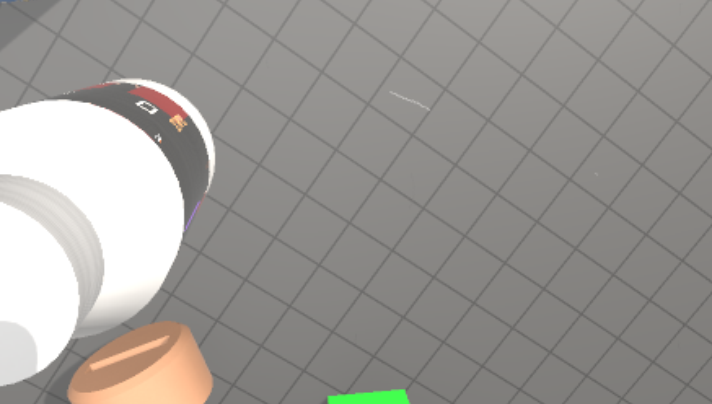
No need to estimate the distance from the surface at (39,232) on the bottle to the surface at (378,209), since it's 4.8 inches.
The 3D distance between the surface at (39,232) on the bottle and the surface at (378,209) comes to 4.8 inches.
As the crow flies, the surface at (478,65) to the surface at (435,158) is 1.2 inches.
